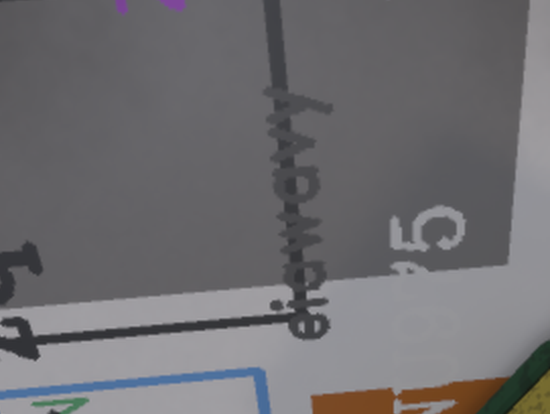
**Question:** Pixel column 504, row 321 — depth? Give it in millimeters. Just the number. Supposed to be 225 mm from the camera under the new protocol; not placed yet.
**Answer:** 169

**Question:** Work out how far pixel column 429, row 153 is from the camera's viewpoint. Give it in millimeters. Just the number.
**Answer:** 146

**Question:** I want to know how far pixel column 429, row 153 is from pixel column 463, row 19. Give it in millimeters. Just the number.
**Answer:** 25

